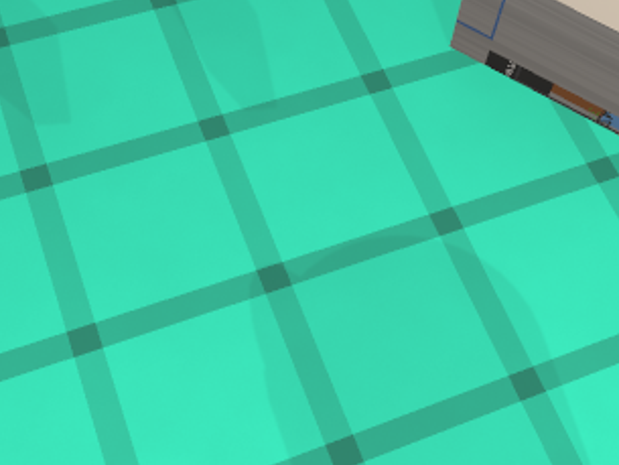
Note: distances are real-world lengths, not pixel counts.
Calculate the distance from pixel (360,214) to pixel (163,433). 9.2cm
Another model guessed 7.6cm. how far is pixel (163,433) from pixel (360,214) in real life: 9.2cm
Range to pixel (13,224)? 25.6cm
